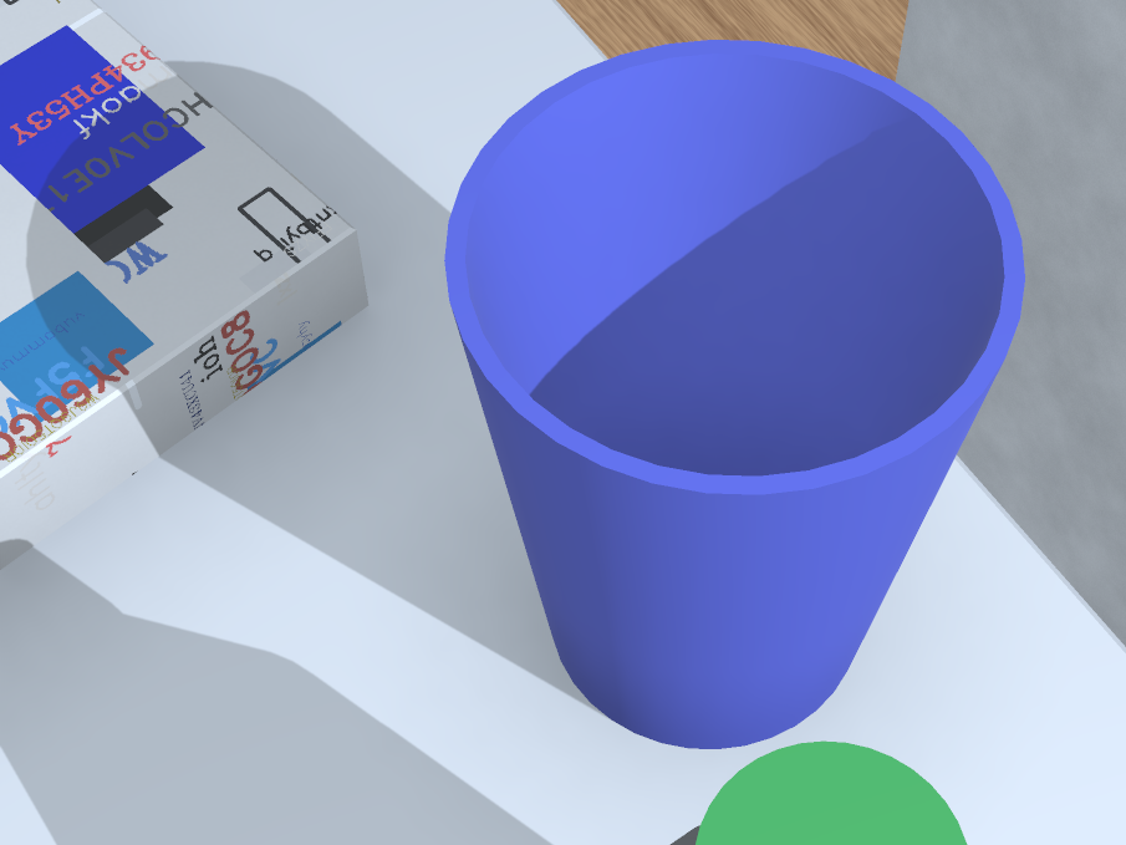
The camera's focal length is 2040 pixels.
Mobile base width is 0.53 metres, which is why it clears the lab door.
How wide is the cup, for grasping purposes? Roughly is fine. About 0.08 metres.
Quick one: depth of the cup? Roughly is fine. I'd say 0.37 metres.
